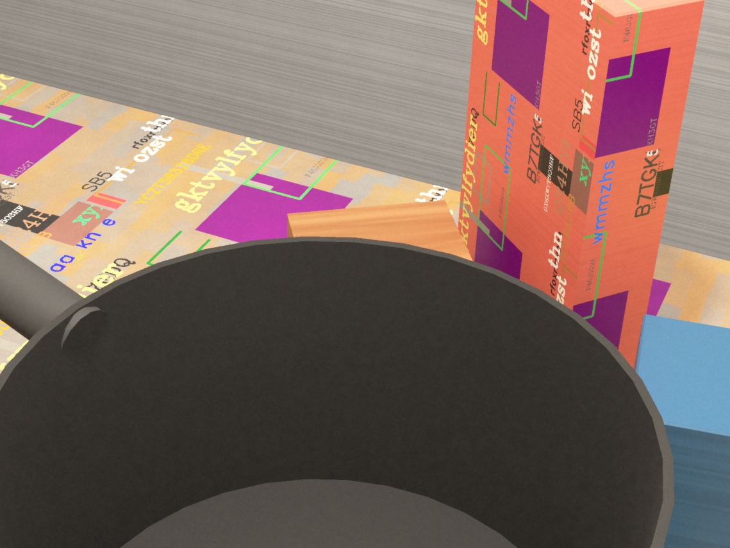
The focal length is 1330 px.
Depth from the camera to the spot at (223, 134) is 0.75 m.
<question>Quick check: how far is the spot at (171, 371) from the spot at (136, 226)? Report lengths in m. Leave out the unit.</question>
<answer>0.22</answer>
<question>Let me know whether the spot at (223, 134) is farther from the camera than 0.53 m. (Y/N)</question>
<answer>Y</answer>
